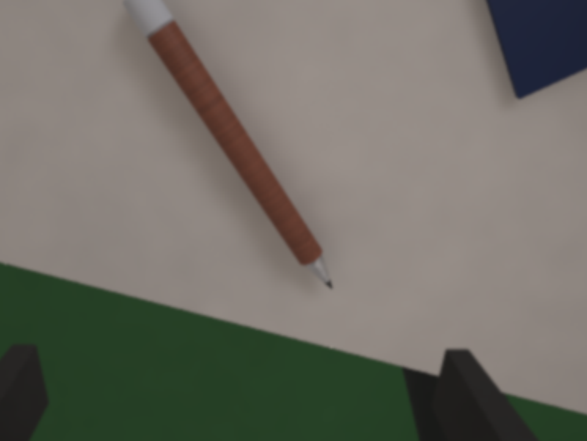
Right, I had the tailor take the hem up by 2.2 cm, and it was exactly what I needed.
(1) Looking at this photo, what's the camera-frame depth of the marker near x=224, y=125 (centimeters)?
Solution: 17.5 cm
